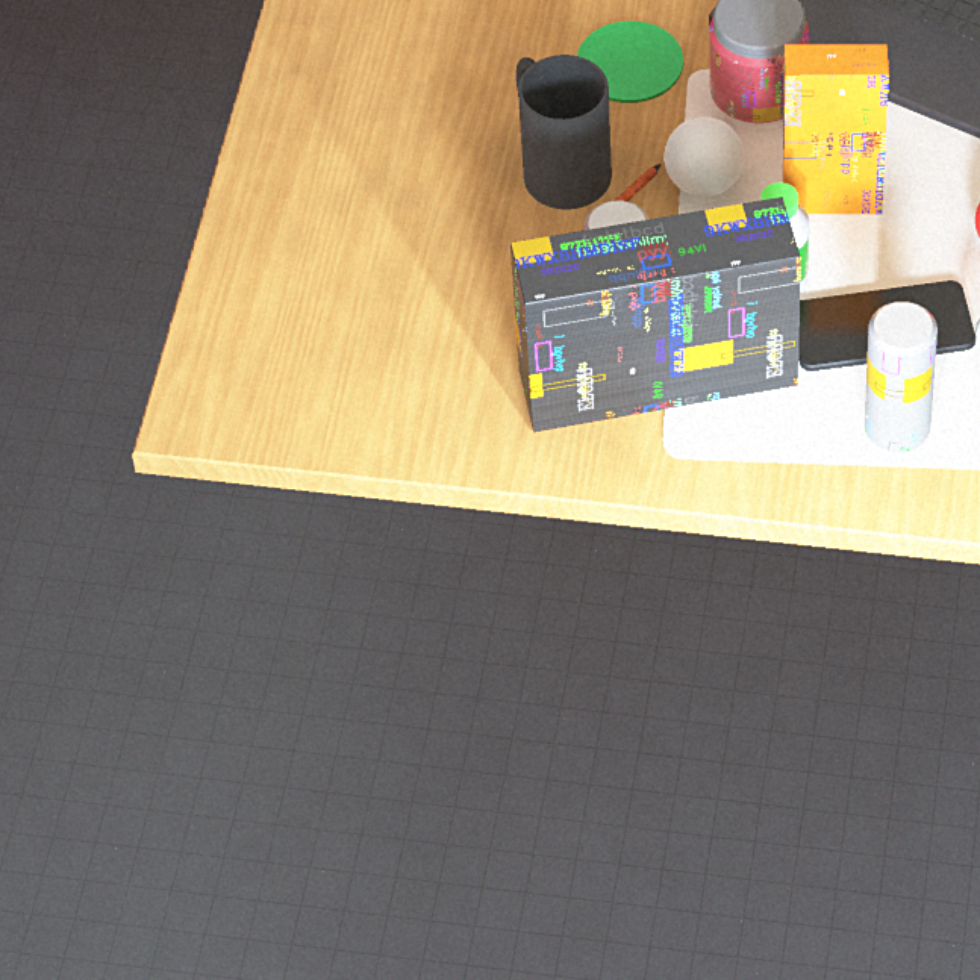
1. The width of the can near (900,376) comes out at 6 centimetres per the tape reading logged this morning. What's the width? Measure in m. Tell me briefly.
Based on your figure, 0.06 m.
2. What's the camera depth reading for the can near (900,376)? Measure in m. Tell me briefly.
The depth is 3.31 m.
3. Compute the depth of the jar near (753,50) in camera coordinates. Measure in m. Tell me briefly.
The depth is 3.57 m.
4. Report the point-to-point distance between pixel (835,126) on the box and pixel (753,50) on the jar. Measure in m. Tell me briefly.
Straight line: 0.14 m.
